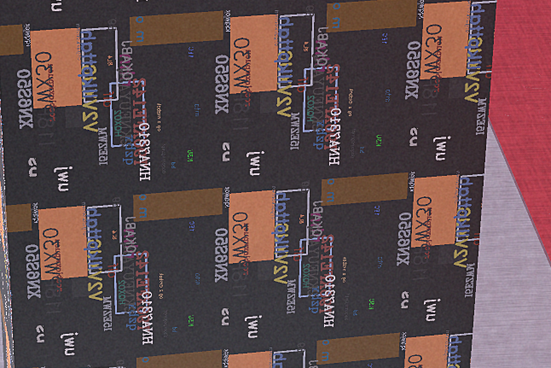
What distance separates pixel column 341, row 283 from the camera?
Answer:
70.6 centimetres
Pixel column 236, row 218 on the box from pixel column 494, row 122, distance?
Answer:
208.4 centimetres
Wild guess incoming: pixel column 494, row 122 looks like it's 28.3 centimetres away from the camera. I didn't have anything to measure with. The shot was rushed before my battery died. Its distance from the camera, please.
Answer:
274.7 centimetres
